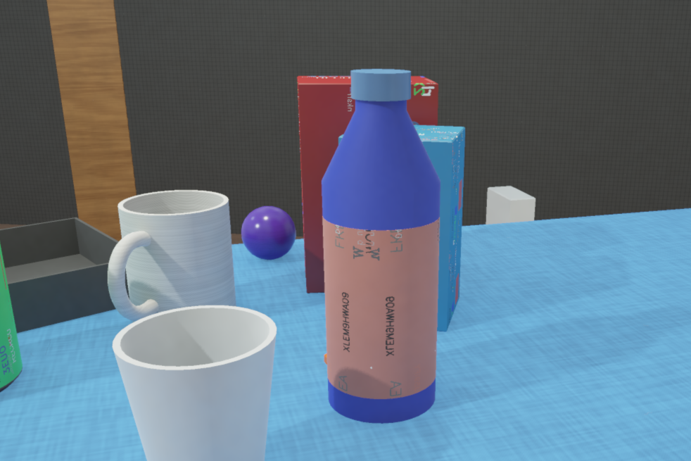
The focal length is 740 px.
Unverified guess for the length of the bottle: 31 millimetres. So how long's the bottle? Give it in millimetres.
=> ~184 millimetres
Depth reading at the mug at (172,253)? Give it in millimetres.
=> ~488 millimetres
